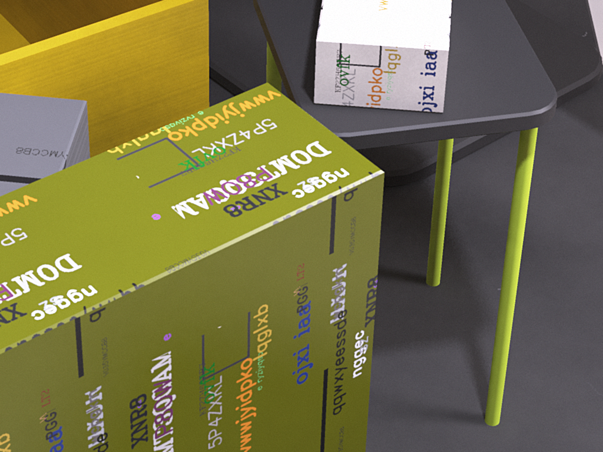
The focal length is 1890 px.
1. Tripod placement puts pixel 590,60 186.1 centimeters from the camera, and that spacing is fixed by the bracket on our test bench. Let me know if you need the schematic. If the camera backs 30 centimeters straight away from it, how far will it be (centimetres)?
216.1 centimeters.
